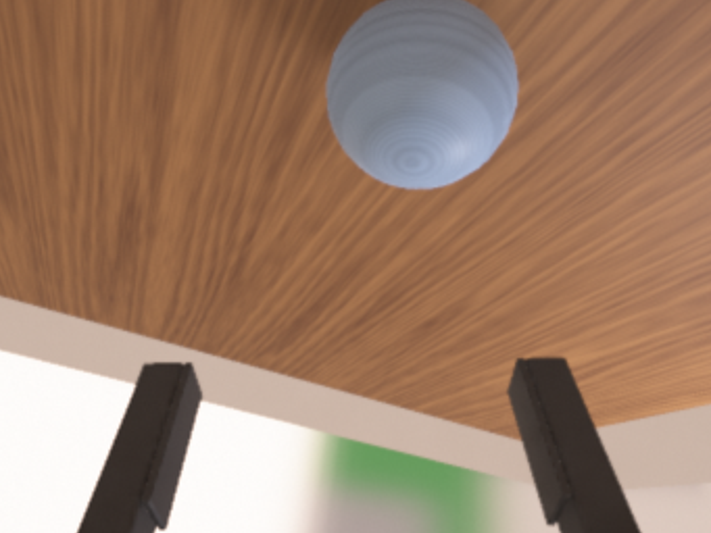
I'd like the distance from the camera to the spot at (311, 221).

I'd estimate 0.28 m.

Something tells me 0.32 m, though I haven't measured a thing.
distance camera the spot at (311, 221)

Approximately 0.28 m.

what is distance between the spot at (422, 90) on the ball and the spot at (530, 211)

Around 0.14 m.

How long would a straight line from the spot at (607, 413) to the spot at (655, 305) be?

Just about 0.22 m.

